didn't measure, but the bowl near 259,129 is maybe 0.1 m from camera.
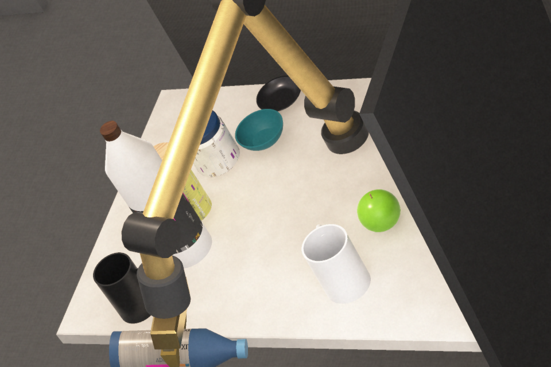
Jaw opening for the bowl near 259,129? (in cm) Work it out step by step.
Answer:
Depth ≈ 311.8 cm
Edge pixels: (237, 142), (282, 119)
Span in pixels = √((282 - 237)² + (142 - 119)²) = 51 px
Focal length ≈ 1780 px
Physical span = depth × span in pixels / focal length = 311.8 × 51 / 1780 = 8.9 cm
